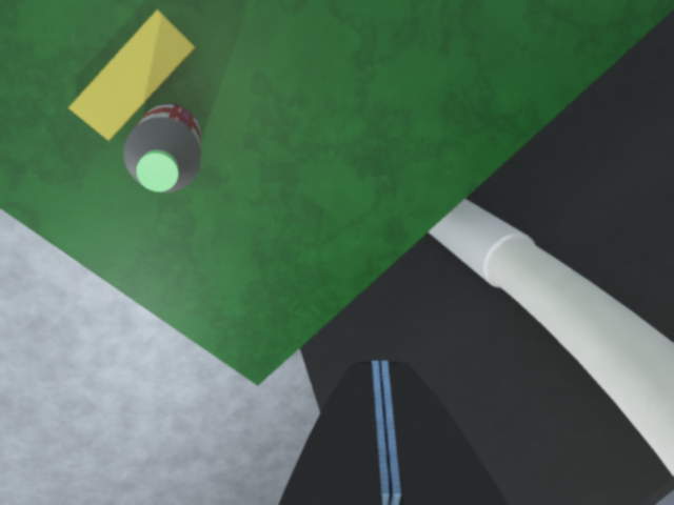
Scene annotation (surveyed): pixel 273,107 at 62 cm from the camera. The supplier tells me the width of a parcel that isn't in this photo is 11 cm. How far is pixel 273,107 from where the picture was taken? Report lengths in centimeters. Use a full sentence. Measured from the camera, pixel 273,107 is 62 cm away.
